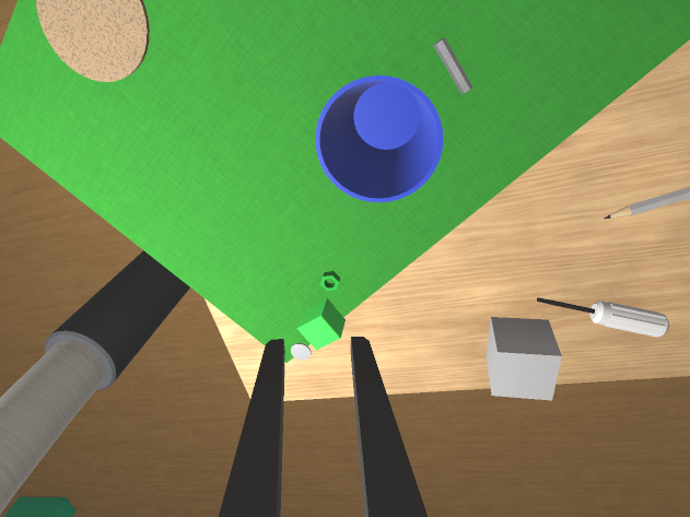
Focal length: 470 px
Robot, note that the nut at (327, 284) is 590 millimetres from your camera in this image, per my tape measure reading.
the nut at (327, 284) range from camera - 590 millimetres.
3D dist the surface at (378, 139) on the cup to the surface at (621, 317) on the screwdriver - 331 millimetres.
